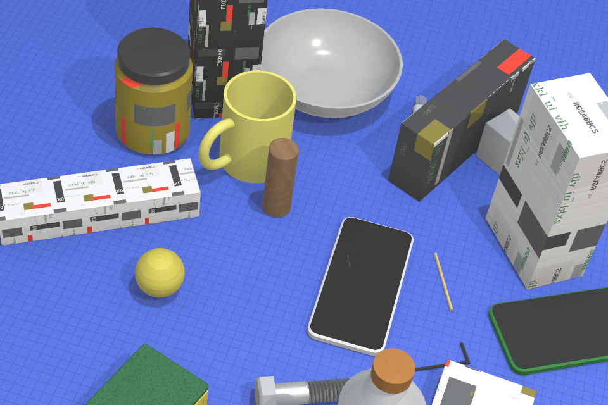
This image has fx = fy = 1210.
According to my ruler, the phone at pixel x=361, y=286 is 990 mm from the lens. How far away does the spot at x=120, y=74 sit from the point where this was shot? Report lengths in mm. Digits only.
1016
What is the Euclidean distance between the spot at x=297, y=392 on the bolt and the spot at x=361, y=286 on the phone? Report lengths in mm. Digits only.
126
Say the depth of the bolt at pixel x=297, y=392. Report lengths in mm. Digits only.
901
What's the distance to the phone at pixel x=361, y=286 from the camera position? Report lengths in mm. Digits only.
990
